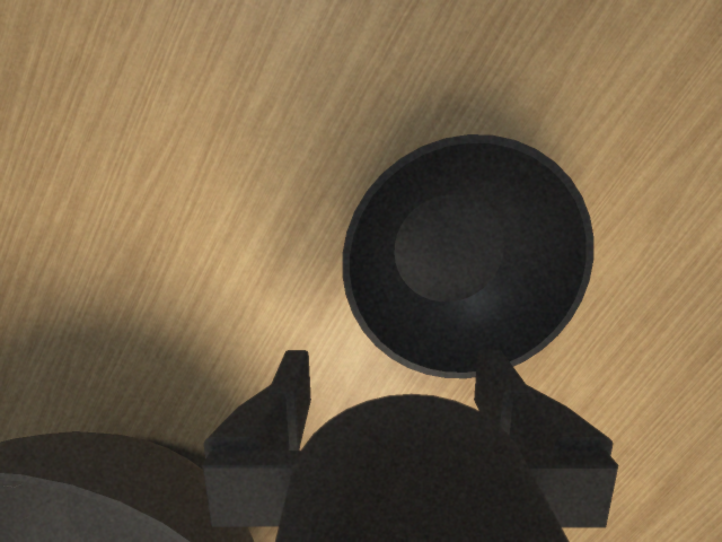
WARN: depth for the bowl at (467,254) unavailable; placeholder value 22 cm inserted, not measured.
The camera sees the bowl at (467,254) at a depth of 18.2 cm.
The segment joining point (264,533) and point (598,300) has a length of 23.8 cm.
